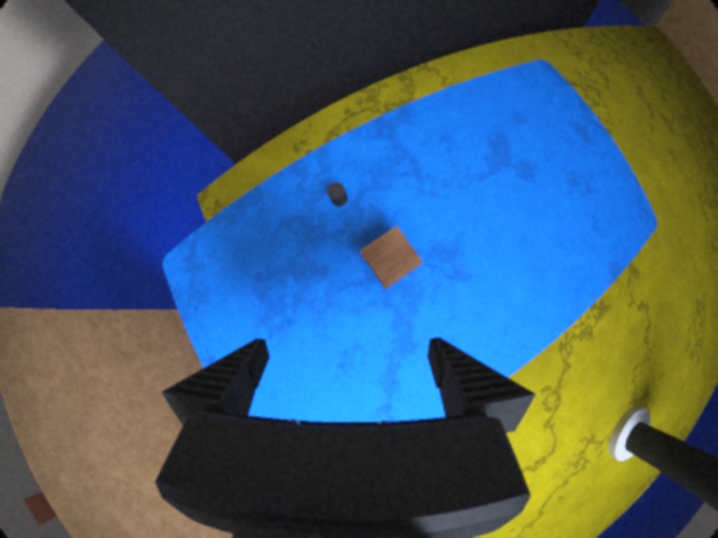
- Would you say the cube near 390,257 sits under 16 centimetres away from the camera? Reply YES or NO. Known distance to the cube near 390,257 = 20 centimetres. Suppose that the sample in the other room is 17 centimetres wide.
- NO.
